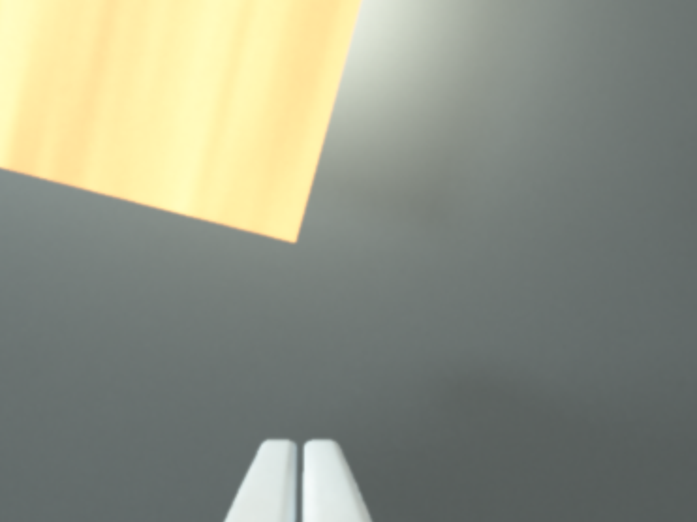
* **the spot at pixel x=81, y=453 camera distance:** 7 inches
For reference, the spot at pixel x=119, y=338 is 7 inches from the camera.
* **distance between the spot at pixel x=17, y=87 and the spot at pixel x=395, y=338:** 4 inches
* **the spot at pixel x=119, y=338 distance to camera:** 7 inches
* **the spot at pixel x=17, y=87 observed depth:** 4 inches
